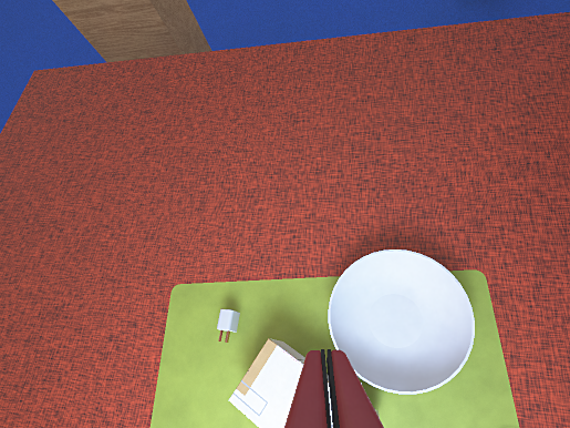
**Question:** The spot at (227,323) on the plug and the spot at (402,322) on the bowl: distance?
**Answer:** 266 millimeters.

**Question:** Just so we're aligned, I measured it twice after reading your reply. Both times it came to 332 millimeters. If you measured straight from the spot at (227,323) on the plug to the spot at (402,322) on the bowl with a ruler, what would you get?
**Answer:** 332 millimeters.

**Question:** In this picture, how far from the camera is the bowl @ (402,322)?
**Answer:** 565 millimeters.

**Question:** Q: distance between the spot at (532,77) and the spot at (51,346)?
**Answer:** 1266 millimeters.

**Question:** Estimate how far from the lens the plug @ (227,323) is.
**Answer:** 607 millimeters.

